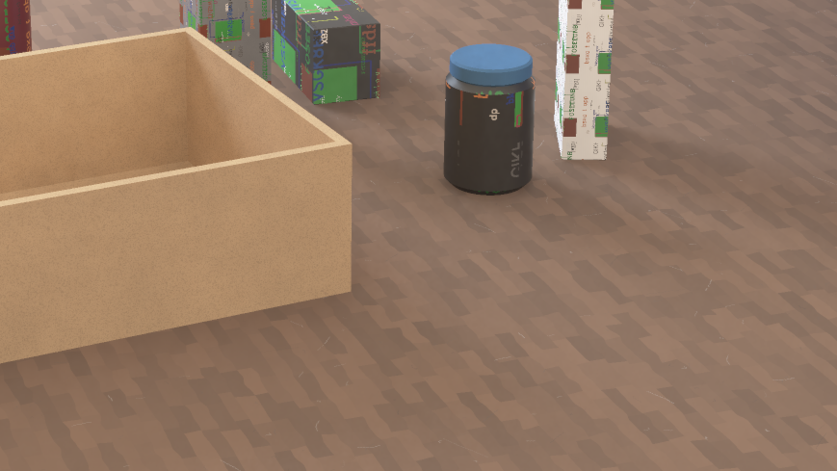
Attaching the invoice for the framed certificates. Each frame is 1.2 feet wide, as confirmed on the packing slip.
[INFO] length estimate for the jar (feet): 0.4
